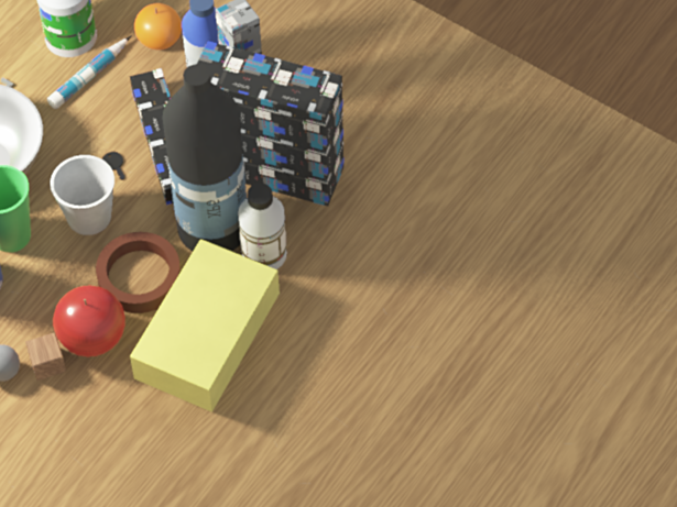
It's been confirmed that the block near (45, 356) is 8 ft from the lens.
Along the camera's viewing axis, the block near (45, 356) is 8 ft out.
